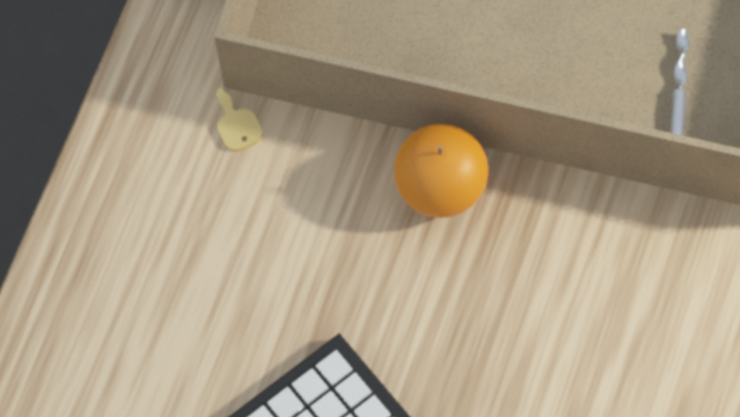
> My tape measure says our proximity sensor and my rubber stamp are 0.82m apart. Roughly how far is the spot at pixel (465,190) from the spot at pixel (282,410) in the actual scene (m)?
0.18m
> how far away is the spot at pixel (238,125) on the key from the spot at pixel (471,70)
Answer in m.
0.16m
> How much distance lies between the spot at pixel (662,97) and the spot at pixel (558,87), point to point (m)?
0.07m
